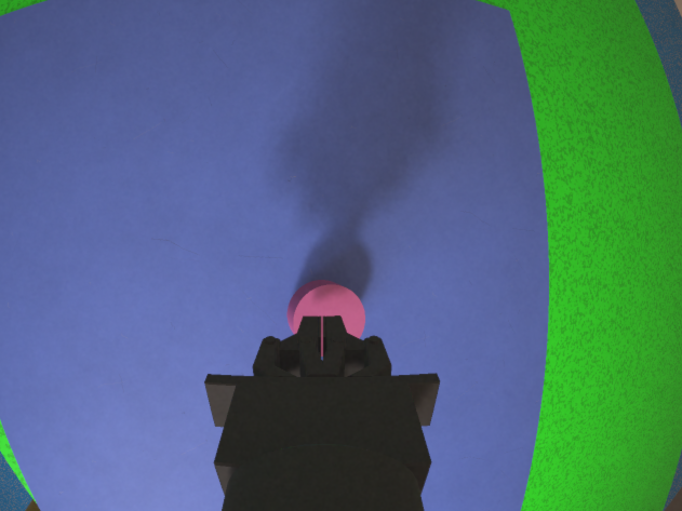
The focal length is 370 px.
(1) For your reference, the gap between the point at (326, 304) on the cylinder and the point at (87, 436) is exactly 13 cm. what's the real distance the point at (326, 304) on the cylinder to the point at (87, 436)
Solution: 13 cm.
